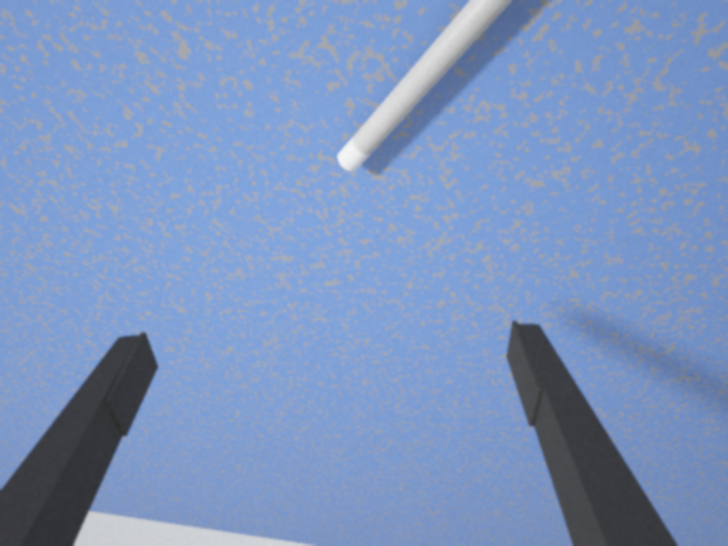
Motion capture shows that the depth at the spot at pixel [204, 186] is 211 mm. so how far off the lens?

211 mm

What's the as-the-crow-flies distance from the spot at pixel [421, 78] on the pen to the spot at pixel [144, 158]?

Approximately 116 mm

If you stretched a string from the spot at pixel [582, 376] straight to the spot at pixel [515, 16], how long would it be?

Approximately 212 mm

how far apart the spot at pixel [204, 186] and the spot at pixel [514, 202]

Approximately 126 mm

